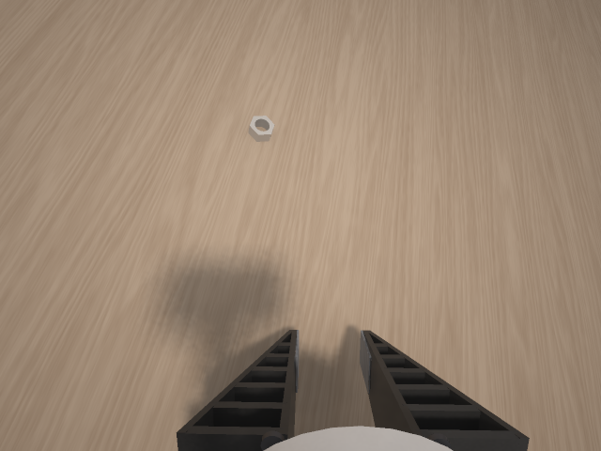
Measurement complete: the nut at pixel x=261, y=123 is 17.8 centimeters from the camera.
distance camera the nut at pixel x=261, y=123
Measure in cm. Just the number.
17.8
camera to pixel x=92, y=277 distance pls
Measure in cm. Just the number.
12.9
